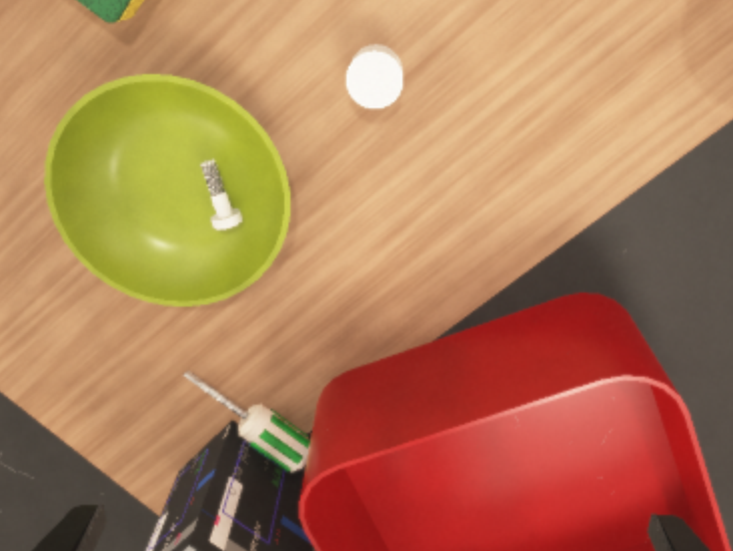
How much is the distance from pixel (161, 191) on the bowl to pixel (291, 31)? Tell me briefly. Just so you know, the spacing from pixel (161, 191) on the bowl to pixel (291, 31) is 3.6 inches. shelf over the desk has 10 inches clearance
Straight line: 3.6 inches.
